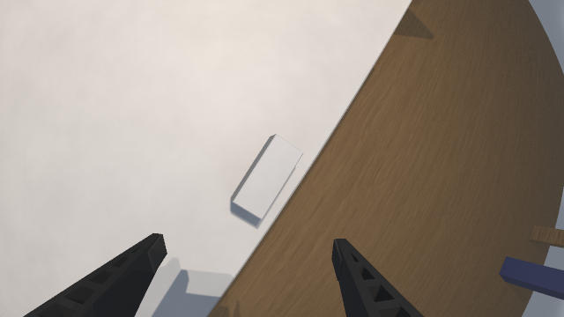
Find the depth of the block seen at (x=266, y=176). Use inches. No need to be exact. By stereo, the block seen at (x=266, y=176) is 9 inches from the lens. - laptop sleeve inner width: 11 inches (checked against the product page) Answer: 9 inches
